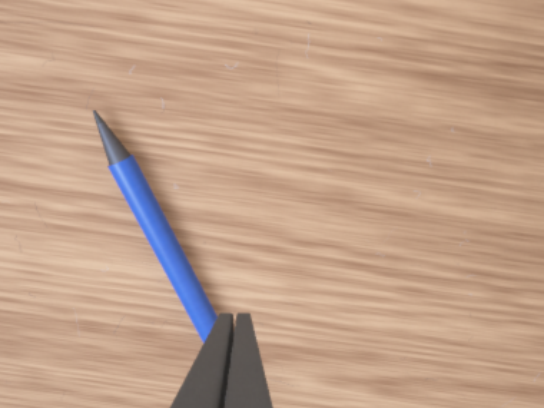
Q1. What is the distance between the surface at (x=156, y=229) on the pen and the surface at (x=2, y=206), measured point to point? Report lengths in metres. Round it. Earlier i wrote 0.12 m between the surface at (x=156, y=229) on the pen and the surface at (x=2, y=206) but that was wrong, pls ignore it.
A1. 0.07 m.

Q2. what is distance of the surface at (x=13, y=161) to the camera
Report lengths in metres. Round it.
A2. 0.19 m.

